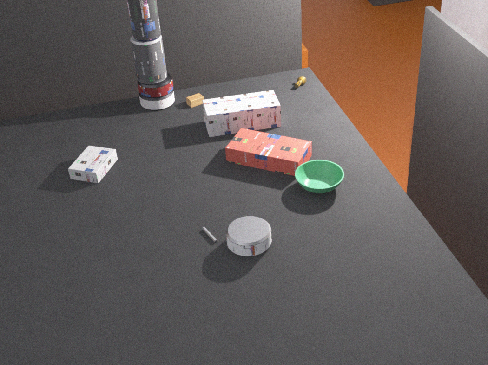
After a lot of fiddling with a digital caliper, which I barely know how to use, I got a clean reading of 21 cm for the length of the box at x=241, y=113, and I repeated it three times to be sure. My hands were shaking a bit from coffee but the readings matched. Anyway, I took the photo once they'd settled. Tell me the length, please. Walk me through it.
Real size = 21.0 cm, as given
No estimate is needed, so the answer is 21.0 cm.
